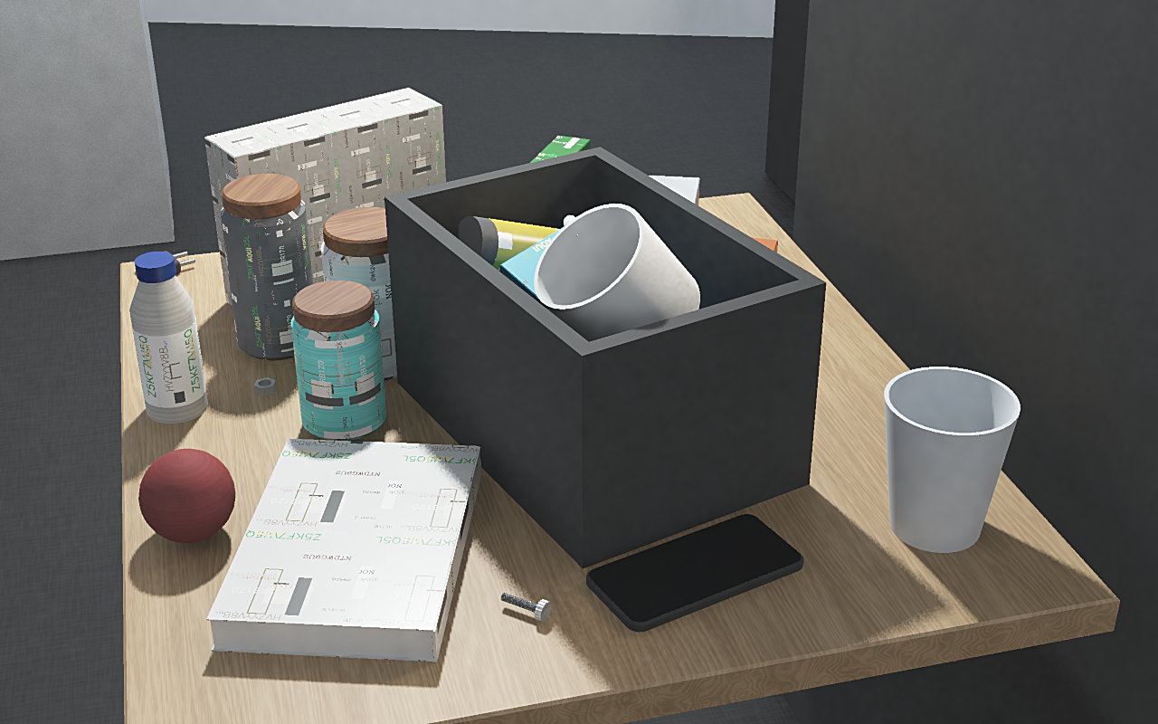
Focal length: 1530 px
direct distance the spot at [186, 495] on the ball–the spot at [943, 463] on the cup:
51.6 cm
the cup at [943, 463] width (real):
7.8 cm
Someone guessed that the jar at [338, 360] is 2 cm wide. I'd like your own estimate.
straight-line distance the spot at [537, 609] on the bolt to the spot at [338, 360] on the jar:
27.7 cm
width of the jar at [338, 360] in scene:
6.5 cm
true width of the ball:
6.5 cm
